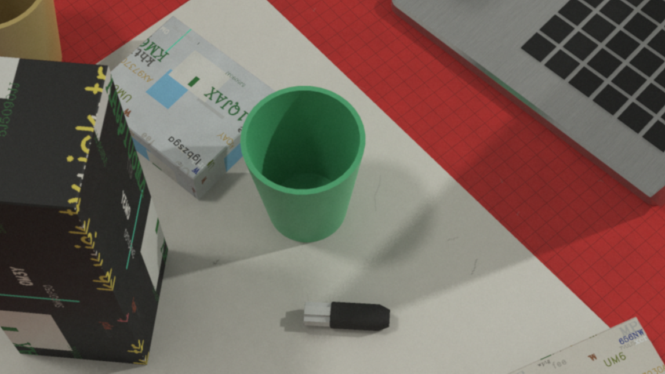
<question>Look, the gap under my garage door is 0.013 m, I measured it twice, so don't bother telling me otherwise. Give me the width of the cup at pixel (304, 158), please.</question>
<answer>0.064 m or so.</answer>
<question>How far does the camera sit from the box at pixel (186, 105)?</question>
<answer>Roughly 0.702 m from the viewpoint.</answer>
